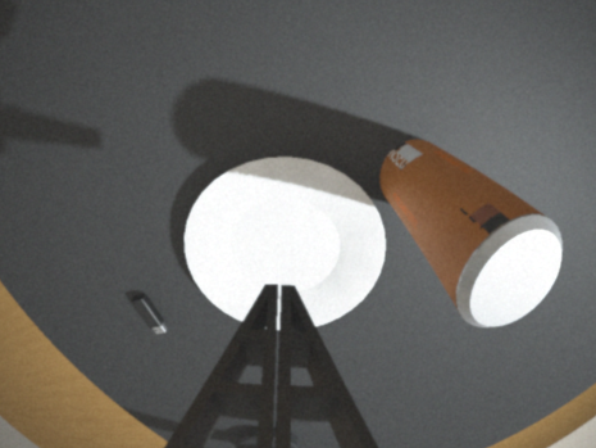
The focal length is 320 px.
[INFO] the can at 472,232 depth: 0.107 m
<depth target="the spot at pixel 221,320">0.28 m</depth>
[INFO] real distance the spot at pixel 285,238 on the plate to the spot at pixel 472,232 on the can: 0.151 m
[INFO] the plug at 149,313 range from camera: 0.265 m
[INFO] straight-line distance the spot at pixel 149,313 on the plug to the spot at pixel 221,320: 0.067 m
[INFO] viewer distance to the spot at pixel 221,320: 0.28 m
